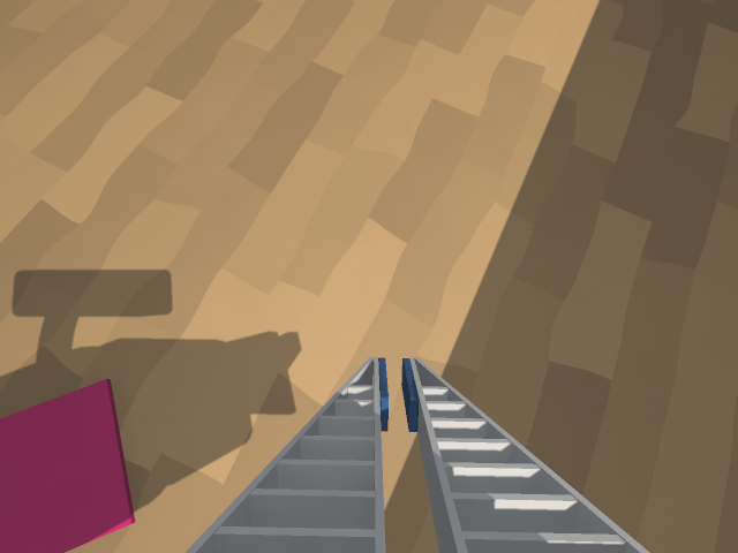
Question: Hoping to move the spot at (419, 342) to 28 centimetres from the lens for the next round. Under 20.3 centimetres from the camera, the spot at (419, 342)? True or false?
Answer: false

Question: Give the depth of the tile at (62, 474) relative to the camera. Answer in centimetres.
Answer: 21.5 centimetres

